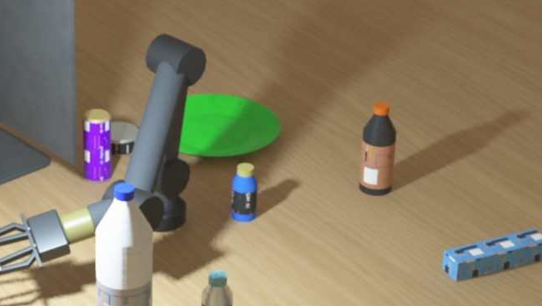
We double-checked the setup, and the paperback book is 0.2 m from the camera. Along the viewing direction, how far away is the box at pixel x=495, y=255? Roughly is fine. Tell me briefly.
About 3.1 m.

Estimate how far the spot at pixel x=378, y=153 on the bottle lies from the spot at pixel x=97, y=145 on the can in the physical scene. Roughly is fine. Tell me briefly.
Roughly 0.5 m in a straight line.

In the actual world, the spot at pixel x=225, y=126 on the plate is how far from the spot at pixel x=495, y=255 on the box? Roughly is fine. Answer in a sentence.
It's about 0.7 m.

